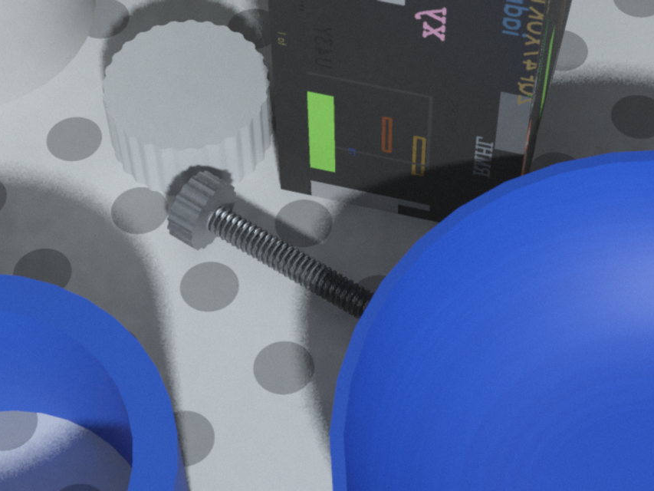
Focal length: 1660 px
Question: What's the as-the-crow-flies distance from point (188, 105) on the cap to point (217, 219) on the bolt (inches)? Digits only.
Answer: 1.3

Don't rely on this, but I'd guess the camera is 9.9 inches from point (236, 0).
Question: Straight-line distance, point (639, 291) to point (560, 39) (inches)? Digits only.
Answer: 3.4

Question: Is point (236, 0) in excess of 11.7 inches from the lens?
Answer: Yes.

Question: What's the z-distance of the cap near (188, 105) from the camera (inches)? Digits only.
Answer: 17.1

